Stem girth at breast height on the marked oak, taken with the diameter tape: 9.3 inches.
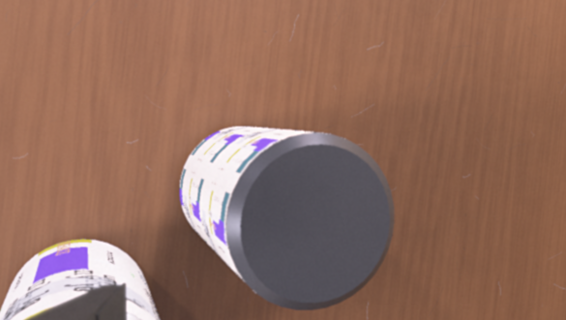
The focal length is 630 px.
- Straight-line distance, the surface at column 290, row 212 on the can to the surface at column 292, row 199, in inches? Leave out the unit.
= 0.2
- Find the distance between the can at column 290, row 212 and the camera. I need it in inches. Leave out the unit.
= 8.8
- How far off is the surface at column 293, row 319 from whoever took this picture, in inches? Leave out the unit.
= 14.1
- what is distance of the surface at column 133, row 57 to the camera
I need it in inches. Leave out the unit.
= 12.7
